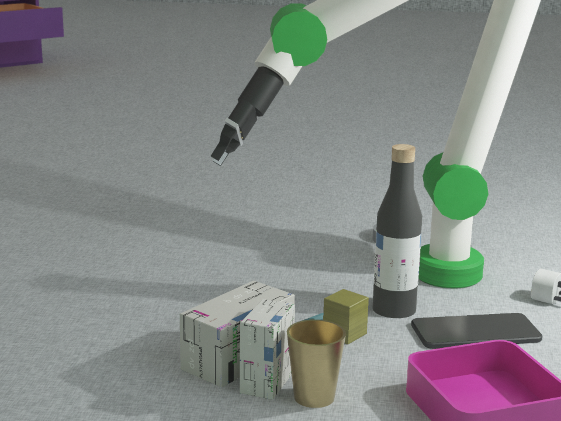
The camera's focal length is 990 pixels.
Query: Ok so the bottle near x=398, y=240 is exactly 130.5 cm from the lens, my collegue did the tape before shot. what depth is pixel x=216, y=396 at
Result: That's 113.9 cm.
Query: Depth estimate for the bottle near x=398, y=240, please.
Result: Using the given value, 130.5 cm.
